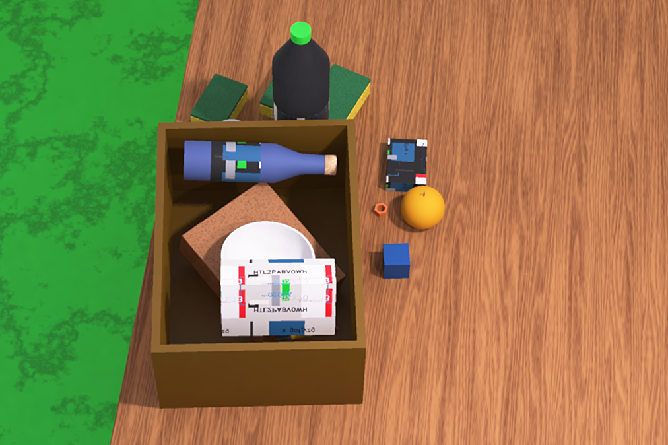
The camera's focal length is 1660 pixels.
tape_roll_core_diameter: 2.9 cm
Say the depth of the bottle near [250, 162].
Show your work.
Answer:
Physical size ≈ 5.8 cm
Opposite edges: (259, 181), (260, 143)
Size in the image = √((260 - 259)² + (181 - 143)²) = 38 px
Distance from the camera = focal length × physical size / size in the image = 1660 × 5.8 / 38 = 253.4 cm
